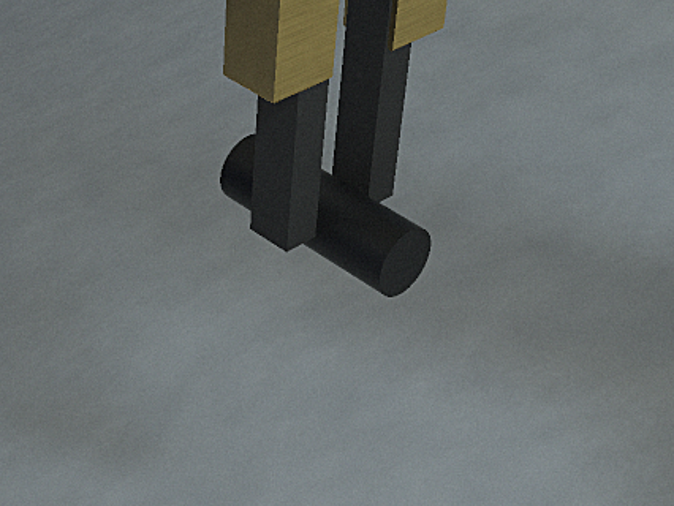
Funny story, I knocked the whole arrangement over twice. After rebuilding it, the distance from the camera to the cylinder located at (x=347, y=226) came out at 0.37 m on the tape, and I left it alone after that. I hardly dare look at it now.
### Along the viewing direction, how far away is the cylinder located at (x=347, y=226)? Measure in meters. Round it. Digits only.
0.37

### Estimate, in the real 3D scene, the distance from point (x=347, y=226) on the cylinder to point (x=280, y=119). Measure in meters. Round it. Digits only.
0.04

